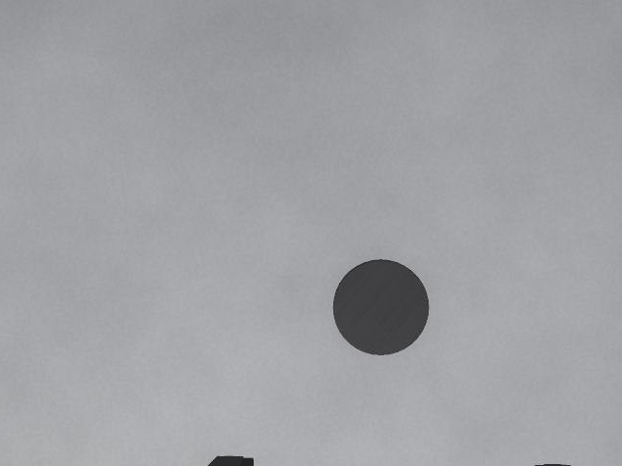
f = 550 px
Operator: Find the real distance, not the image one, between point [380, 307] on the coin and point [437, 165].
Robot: about 0.039 meters
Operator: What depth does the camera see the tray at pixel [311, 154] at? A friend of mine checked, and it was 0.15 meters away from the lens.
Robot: 0.15 meters
